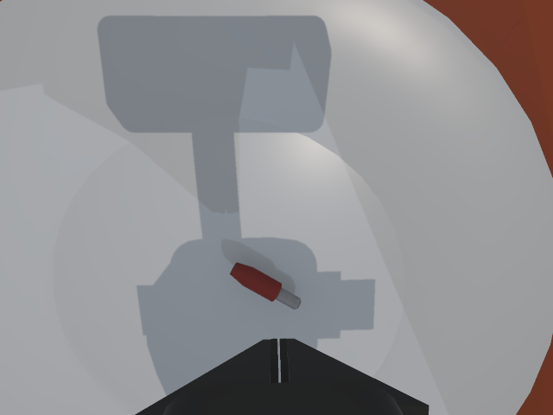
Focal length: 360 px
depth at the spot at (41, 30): 12 centimeters.
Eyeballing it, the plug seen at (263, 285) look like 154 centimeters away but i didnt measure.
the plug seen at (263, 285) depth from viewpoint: 15 centimeters.
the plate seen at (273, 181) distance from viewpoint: 15 centimeters.
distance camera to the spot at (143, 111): 14 centimeters.
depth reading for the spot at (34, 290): 16 centimeters.
